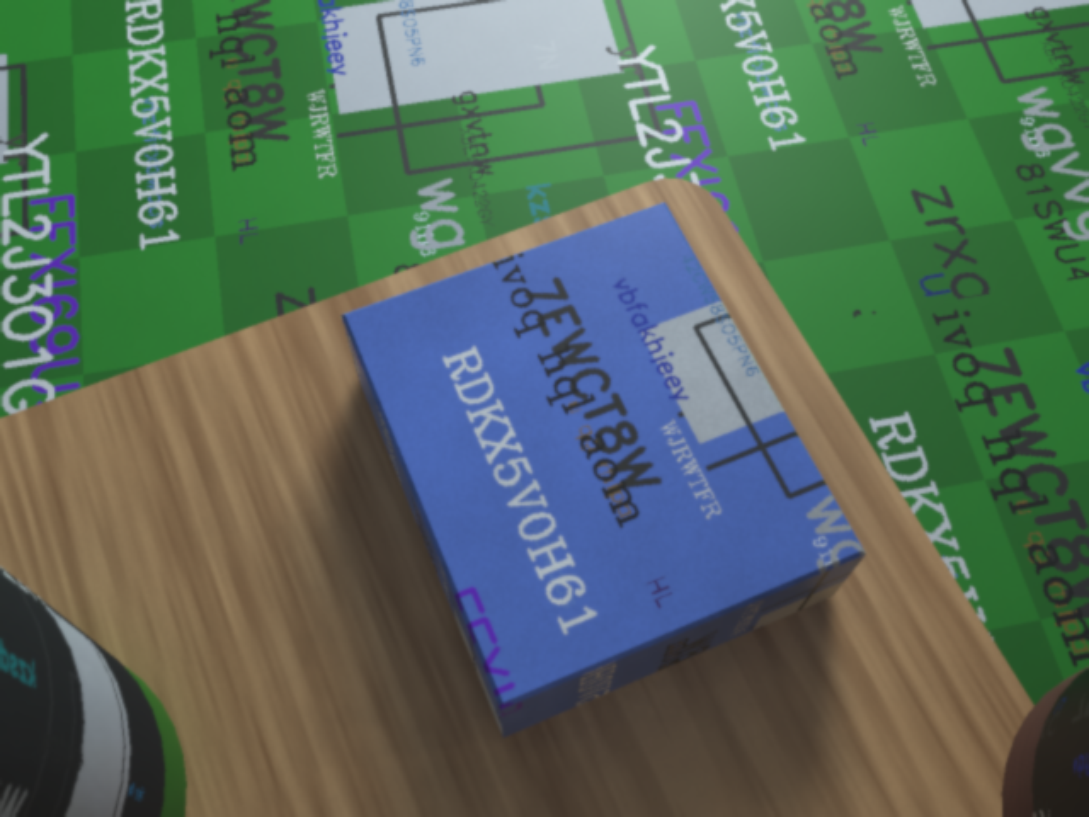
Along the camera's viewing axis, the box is 8.7 inches out.
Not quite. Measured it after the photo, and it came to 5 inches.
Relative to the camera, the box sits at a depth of 5 inches.
